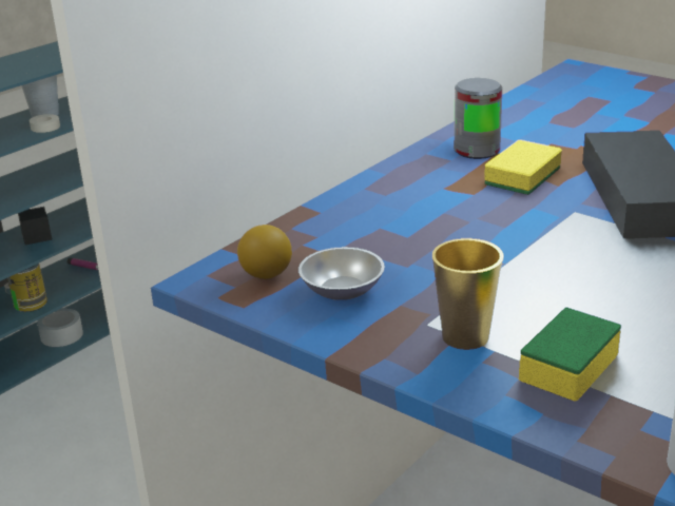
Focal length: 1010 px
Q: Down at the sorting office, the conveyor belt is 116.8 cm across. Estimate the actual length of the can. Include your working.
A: Depth ≈ 155.9 cm
Endpoints: (476, 158), (479, 78)
Apparent span = √((479 - 476)² + (158 - 78)²) = 80 px
Real span = depth × apparent span / focal length = 155.9 × 80 / 1010 = 12.3 cm
